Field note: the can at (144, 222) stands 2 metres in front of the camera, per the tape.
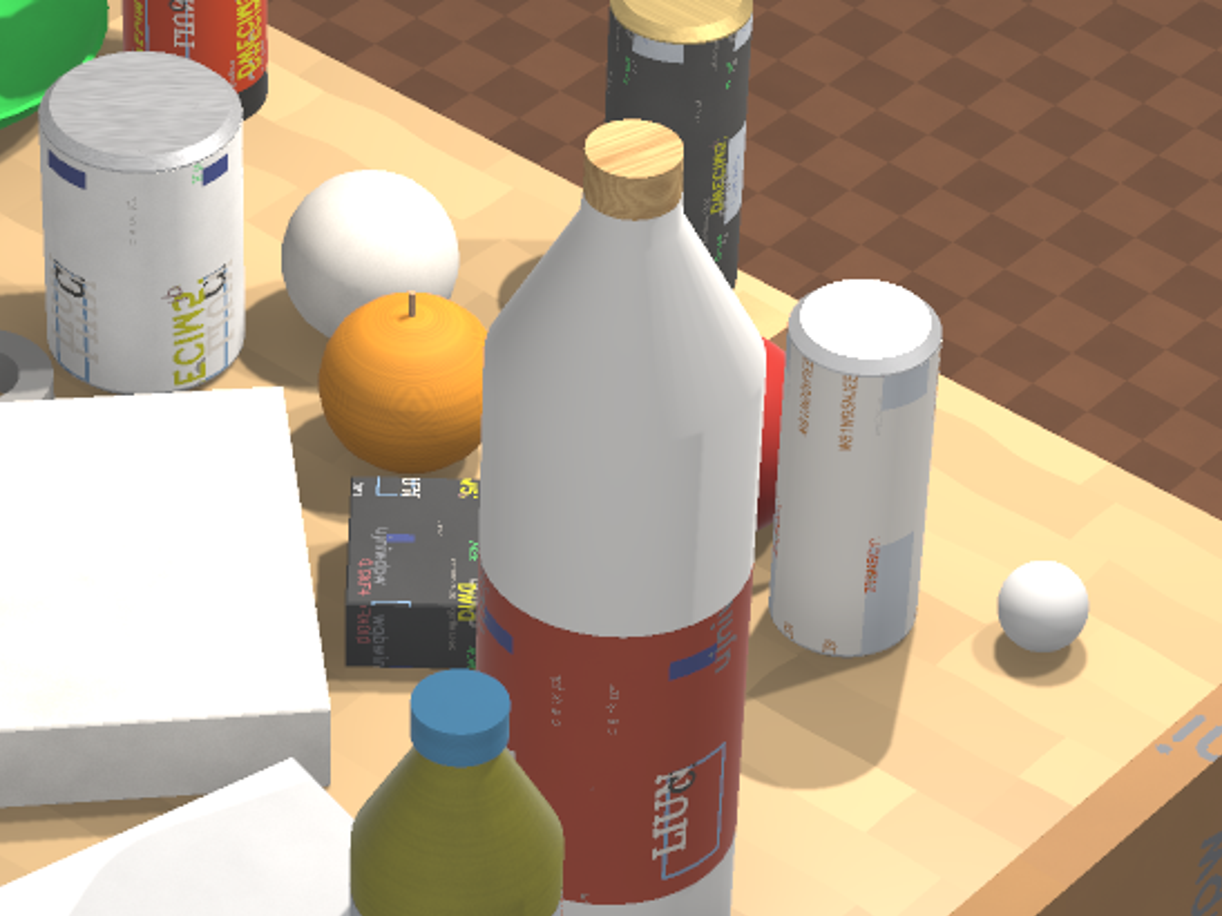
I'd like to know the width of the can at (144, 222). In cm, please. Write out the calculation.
Depth ≈ 200.0 cm (given)
Edges: (44, 224), (243, 222)
Apparent size = √((243 - 44)² + (224 - 222)²) = 199 px
Focal length ≈ 5600 px
Actual size = depth × apparent size / focal length = 200.0 × 199 / 5600 = 7.1 cm
